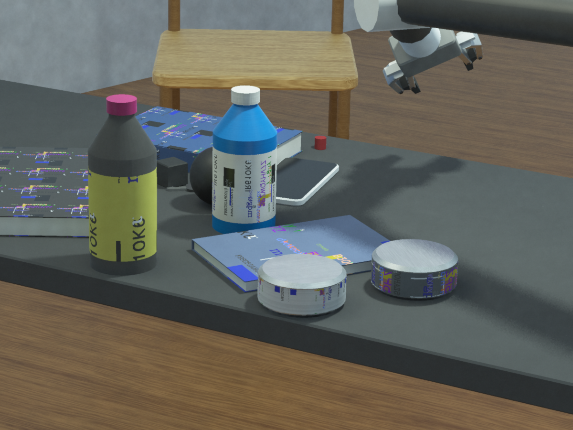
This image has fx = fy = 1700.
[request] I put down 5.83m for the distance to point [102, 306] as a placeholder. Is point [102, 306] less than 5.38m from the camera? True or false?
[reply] True
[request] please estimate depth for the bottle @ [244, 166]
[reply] Looks like 1.78m.
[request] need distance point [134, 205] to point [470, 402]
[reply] Roughly 1.63m.
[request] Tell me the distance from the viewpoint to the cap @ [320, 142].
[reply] Somewhere near 2.1m.
